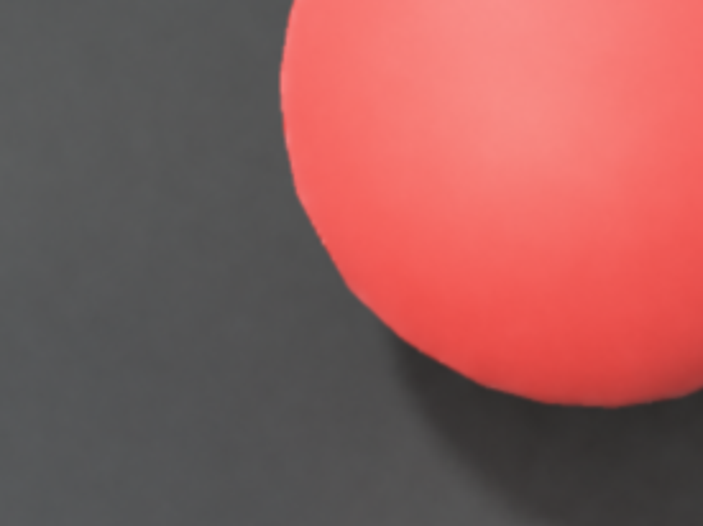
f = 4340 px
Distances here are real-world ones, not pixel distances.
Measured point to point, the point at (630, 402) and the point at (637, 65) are 5.2 cm apart.
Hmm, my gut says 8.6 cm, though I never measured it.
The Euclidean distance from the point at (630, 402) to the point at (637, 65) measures 5.2 cm.
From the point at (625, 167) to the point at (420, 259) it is 2.9 cm.
